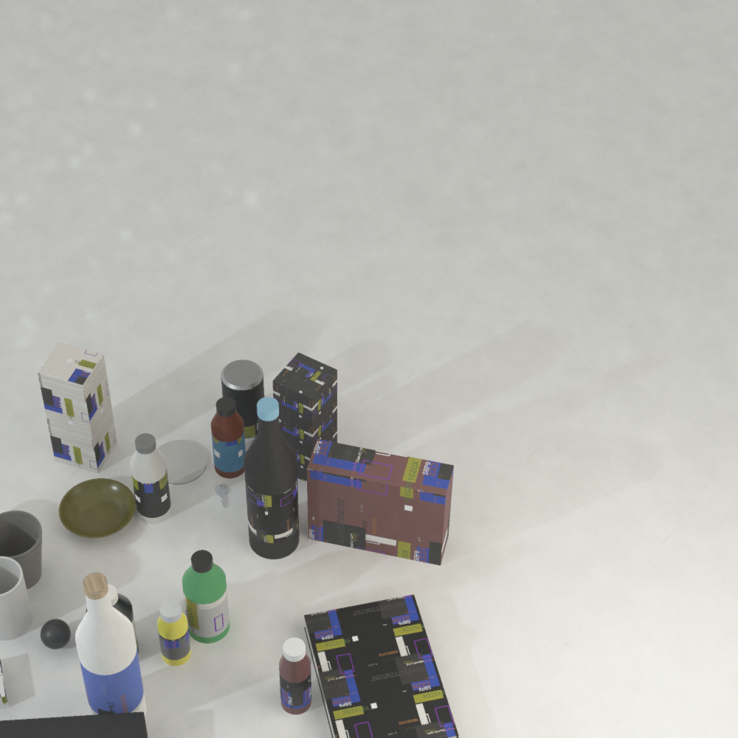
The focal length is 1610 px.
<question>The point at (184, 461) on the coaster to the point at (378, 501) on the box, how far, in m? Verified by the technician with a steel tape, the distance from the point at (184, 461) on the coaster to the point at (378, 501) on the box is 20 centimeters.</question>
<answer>0.2m.</answer>
